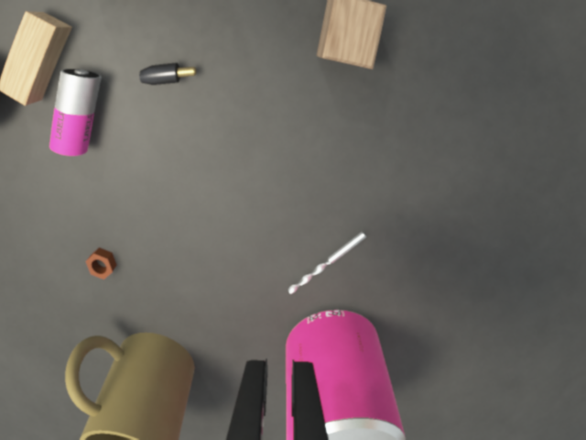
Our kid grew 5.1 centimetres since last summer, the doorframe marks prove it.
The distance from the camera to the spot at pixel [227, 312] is 30 centimetres.
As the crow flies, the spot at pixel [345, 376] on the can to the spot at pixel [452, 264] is 12 centimetres.
